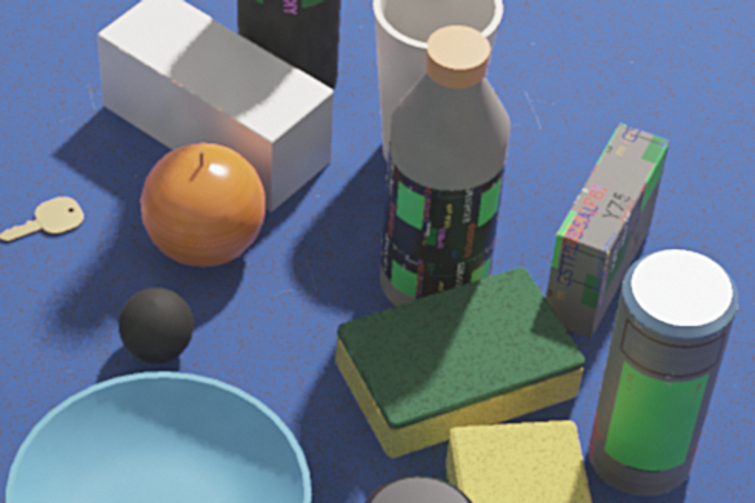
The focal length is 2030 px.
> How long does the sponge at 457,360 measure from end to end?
approx. 114 mm
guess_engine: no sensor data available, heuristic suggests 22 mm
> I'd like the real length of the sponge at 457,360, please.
approx. 114 mm
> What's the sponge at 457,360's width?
approx. 76 mm
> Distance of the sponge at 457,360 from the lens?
approx. 1042 mm
